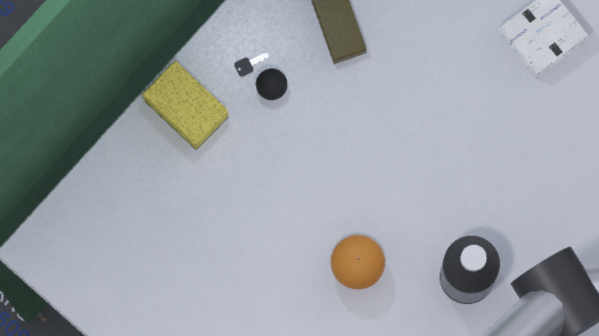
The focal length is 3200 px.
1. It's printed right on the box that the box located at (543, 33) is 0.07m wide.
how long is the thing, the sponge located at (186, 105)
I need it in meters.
Approx. 0.08m
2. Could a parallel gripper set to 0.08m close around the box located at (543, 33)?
Yep
